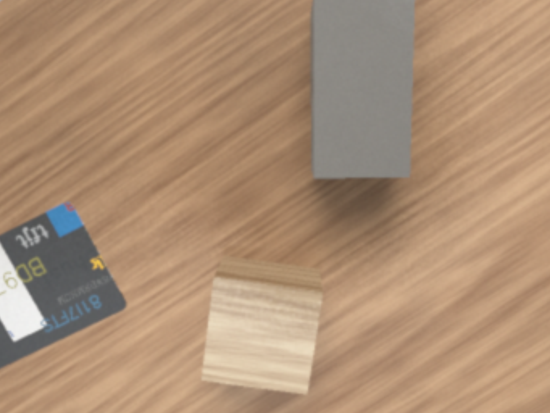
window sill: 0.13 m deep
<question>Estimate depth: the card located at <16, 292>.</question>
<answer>The camera is separated from the card located at <16, 292> by 0.324 m.</answer>
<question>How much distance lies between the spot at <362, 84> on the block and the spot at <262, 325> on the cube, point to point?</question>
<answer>A string stretched from the spot at <362, 84> on the block to the spot at <262, 325> on the cube would measure 0.098 m.</answer>
